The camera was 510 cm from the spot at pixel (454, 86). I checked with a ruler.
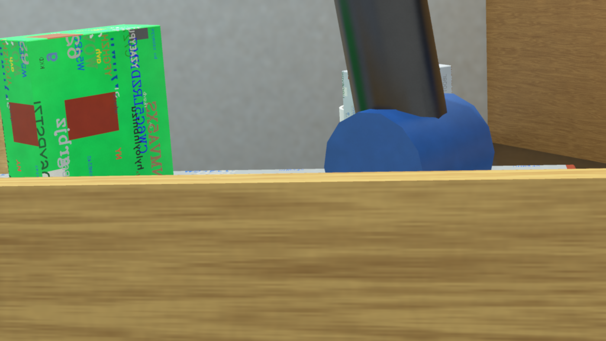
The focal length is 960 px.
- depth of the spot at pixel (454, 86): 510 cm.
